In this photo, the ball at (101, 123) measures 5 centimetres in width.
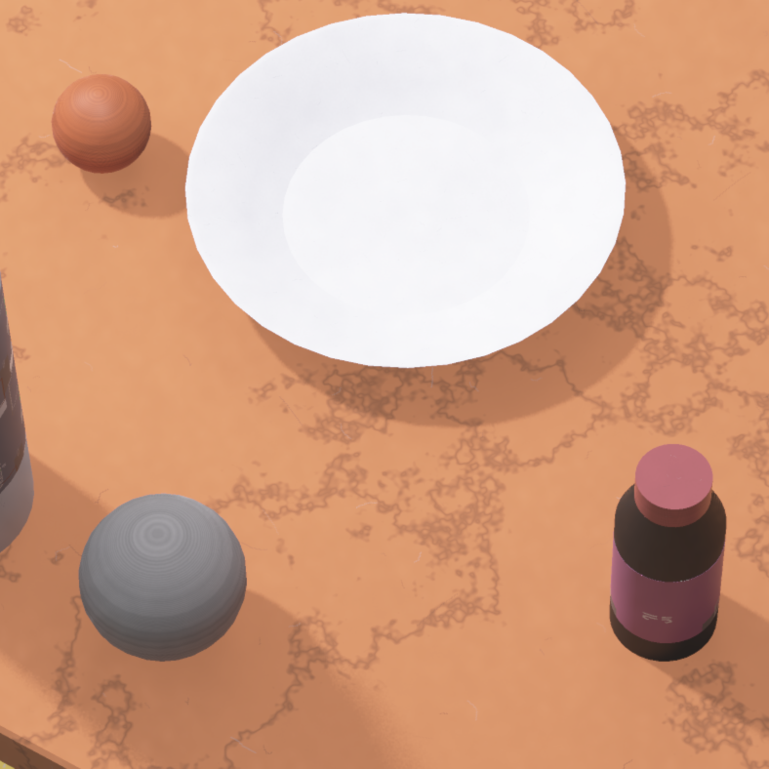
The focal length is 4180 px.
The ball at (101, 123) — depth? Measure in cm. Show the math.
True span ~ 5.0 cm (from the question)
Edges: (52, 123), (150, 123)
Span in pixels = 150 - 52 = 98 px
Distance = focal length * true span / span in pixels = 4180 * 5.0 / 98 = 213.3 cm
